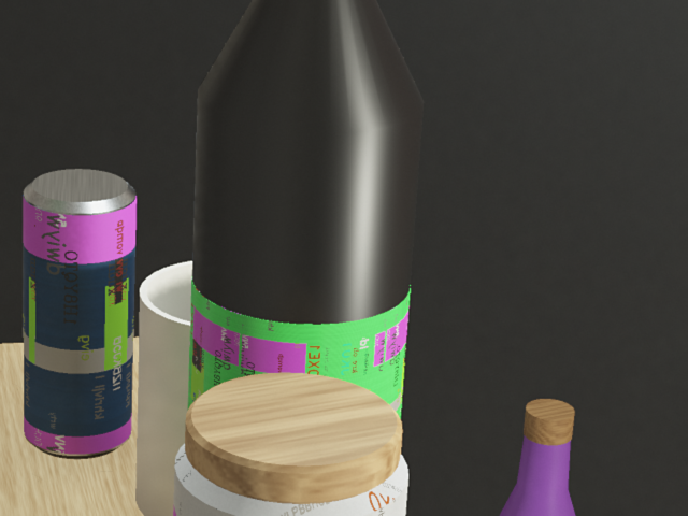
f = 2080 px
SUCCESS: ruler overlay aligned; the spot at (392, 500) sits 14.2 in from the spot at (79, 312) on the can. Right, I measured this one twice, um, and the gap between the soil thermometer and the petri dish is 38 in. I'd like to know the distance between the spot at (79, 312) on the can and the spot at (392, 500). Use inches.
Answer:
14.2
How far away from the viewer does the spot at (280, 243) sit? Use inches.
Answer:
38.8
